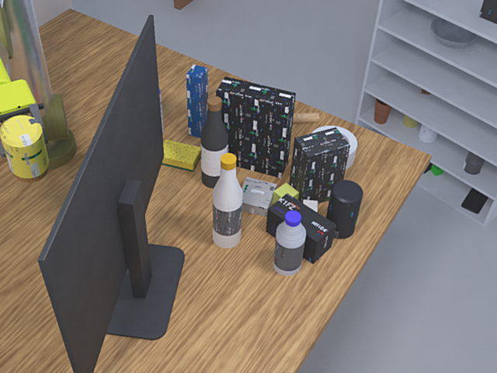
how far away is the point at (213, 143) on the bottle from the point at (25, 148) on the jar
around 0.451 meters
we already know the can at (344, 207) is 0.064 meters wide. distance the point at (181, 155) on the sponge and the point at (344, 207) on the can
around 0.422 meters
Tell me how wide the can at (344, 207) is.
0.064 meters
